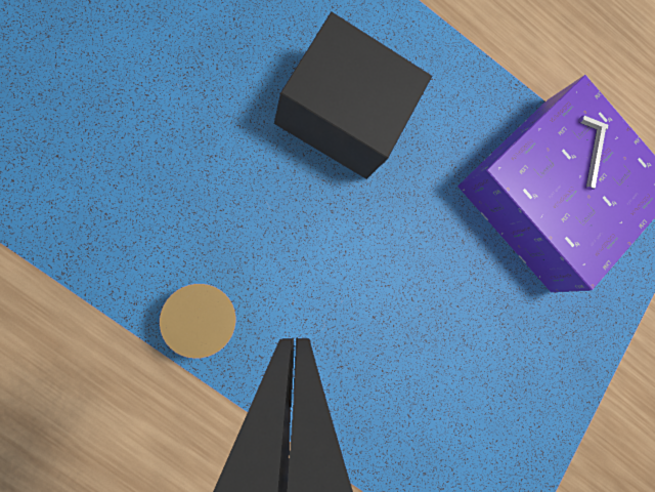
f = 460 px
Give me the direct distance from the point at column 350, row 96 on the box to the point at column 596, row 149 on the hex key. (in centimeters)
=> ~20.7 cm
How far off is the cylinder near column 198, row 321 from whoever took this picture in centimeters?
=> ~32.5 cm
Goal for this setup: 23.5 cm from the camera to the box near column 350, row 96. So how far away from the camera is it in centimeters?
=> ~33.9 cm
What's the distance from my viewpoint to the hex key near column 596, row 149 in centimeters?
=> ~37.7 cm
